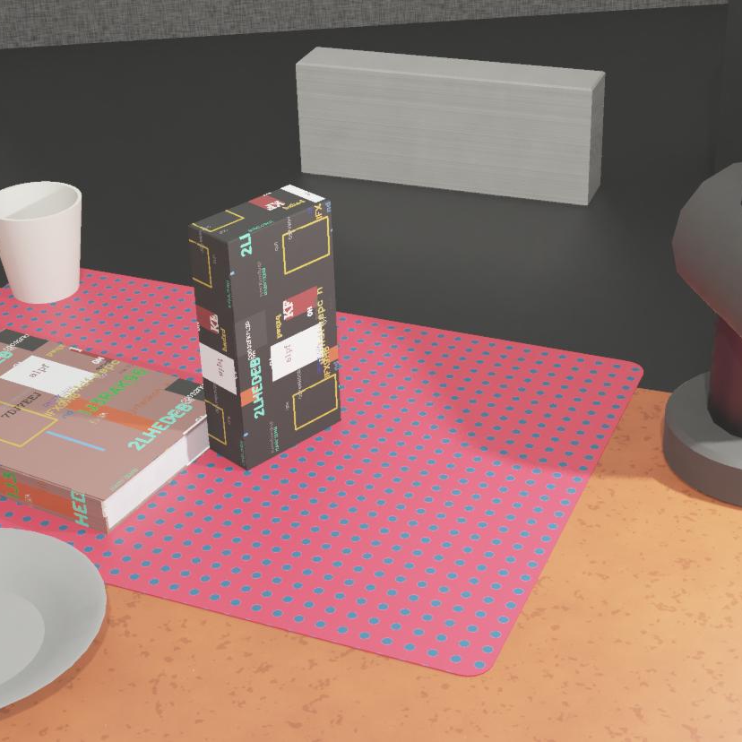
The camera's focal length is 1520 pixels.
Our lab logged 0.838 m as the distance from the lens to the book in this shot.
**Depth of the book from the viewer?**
0.838 m

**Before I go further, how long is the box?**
0.144 m

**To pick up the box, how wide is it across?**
0.078 m

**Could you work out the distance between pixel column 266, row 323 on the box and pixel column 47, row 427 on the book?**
0.14 m

